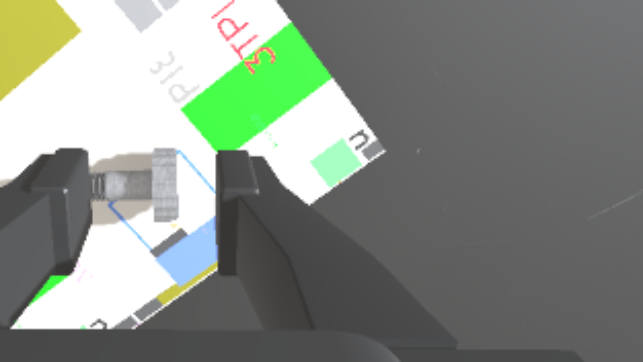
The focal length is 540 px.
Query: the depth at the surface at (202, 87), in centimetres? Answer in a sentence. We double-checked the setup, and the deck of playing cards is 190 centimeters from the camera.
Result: Relative to the camera, the surface at (202, 87) sits at a depth of 17.2 centimeters.
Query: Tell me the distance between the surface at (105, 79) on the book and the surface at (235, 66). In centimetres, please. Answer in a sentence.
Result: A string stretched from the surface at (105, 79) on the book to the surface at (235, 66) would measure 4.2 centimeters.
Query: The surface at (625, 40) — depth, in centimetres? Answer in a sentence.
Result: The z-distance from the camera to the surface at (625, 40) is 22.8 centimeters.
